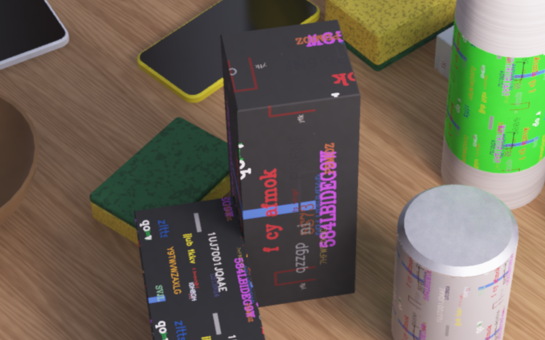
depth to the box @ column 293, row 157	0.888 metres
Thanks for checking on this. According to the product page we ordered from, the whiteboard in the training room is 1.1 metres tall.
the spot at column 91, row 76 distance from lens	1.15 metres
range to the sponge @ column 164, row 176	1.042 metres
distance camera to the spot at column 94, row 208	1.037 metres
